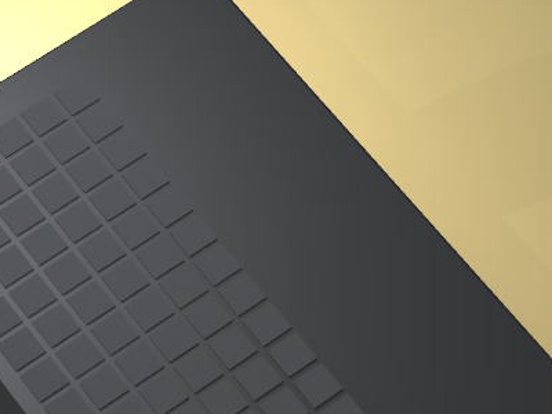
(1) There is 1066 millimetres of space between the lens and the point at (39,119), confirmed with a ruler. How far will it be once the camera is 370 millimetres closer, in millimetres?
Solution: 696
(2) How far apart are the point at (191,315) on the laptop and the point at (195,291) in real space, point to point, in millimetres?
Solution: 12
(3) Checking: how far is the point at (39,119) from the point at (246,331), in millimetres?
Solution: 149
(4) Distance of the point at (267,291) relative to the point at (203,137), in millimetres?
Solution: 87
